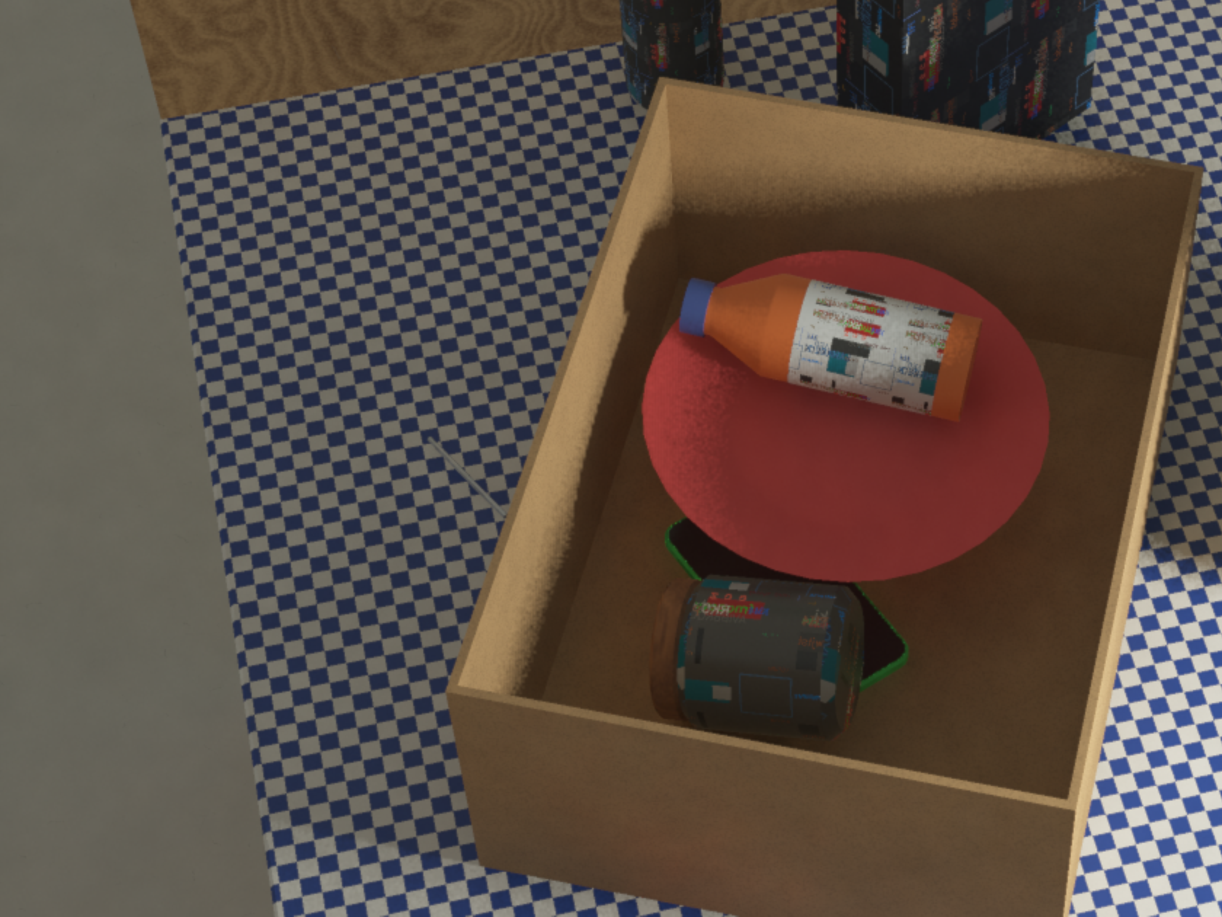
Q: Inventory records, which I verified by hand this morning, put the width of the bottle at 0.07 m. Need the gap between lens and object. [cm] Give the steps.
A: Real span = 7.0 cm (your figure)
Edge pixels: (815, 387), (839, 287)
Span in pixels = √((839 - 815)² + (387 - 287)²) = 103 px
Focal length ≈ 3110 px
Depth = focal length × real span / span in pixels = 3110 × 7.0 / 103 = 211.4 cm
